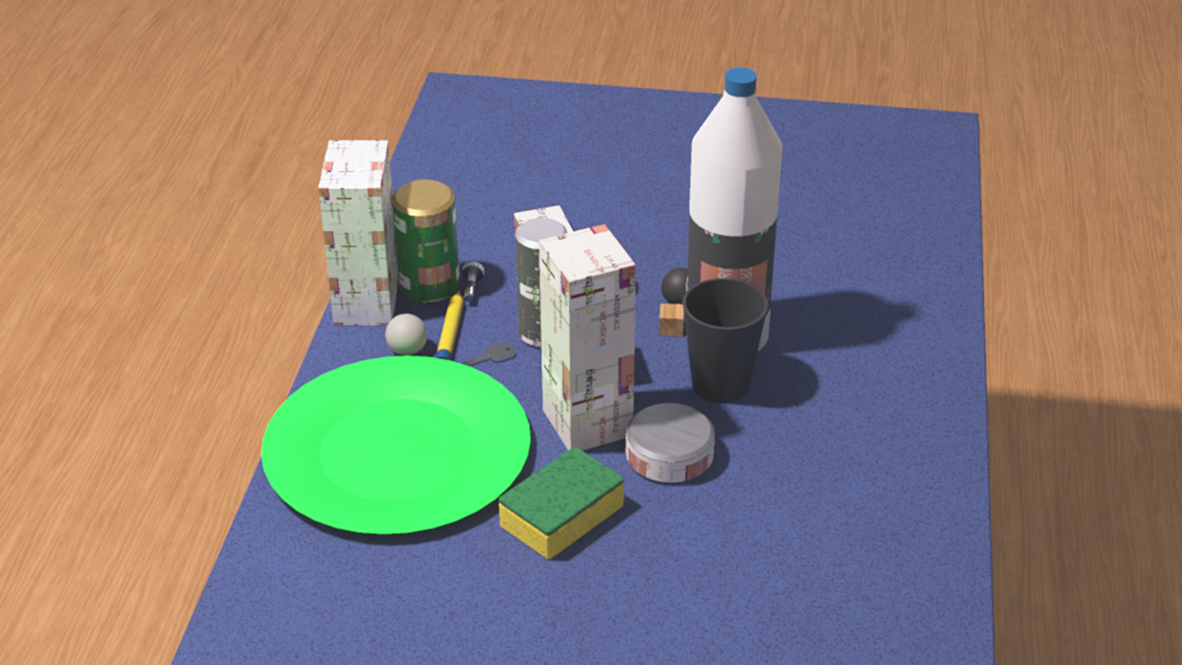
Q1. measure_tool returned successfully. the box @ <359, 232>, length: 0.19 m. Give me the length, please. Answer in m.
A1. It's 0.19 m, as stated.

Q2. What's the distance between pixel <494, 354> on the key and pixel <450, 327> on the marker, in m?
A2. Straight line: 0.06 m.

